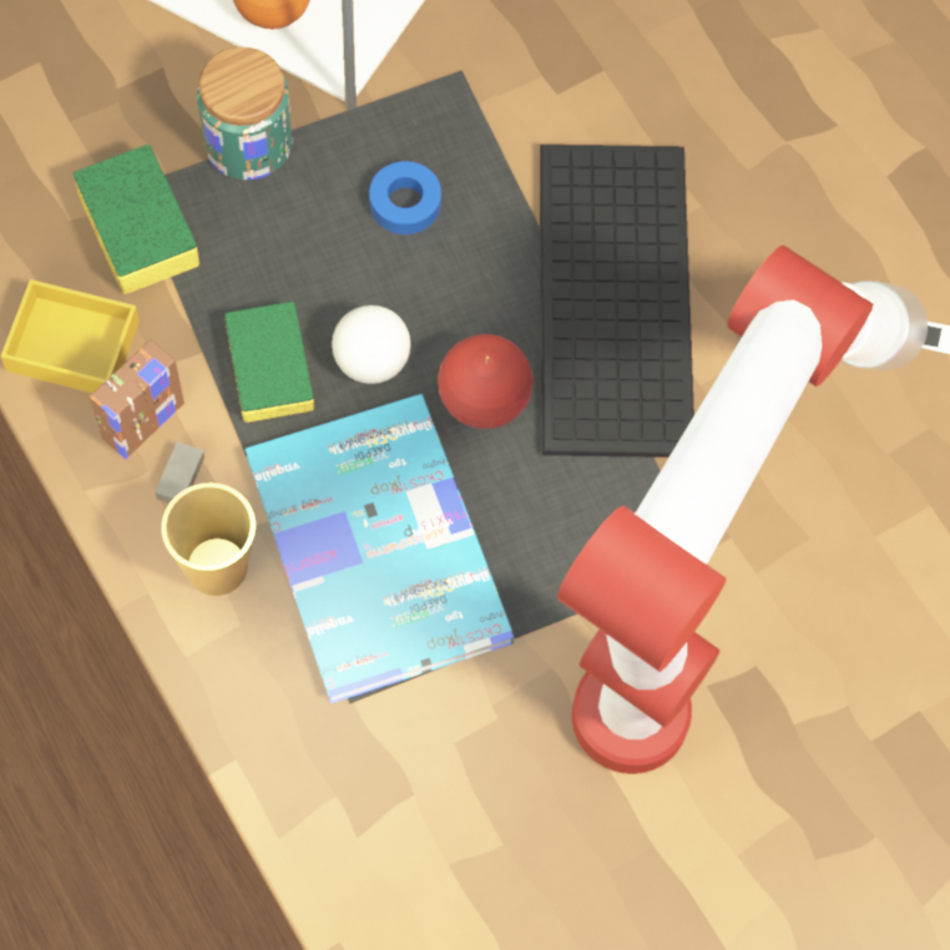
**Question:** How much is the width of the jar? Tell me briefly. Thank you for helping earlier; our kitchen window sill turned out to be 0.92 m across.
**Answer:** 0.08 m, roughly.

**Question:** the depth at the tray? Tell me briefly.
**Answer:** Looks like 1.97 m.

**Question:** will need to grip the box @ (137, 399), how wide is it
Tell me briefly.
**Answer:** Probably around 0.09 m.

